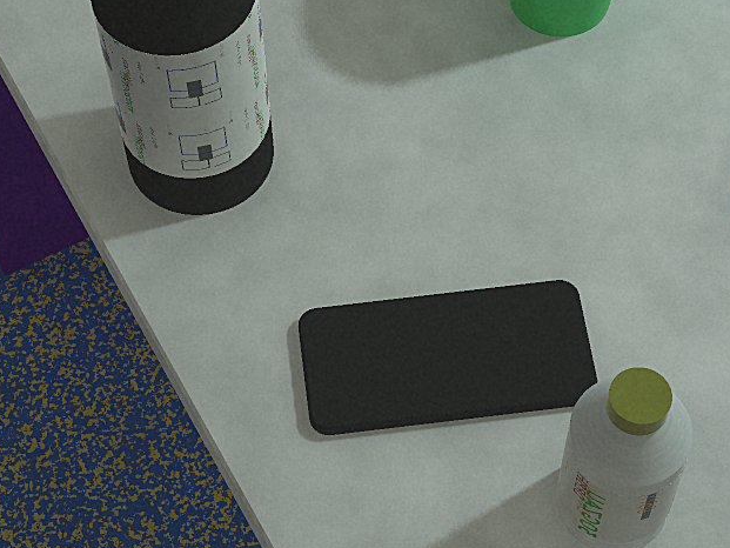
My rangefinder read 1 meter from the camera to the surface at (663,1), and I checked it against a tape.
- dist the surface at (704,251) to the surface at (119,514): 0.79 meters.
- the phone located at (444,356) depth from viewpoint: 0.88 meters.
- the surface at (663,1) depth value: 1 meter.
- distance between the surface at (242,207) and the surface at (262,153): 0.03 meters.
